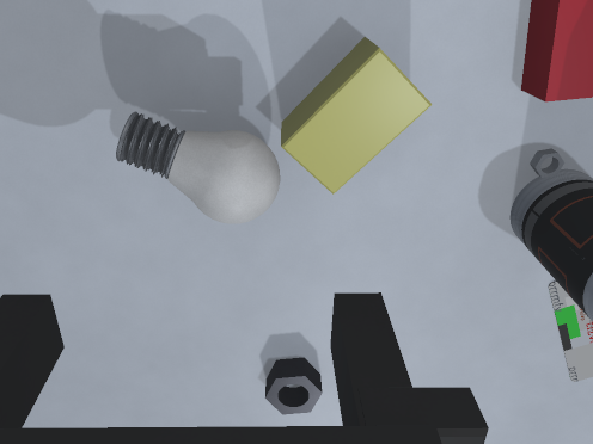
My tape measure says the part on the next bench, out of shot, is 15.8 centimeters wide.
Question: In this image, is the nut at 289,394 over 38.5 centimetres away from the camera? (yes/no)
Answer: No.

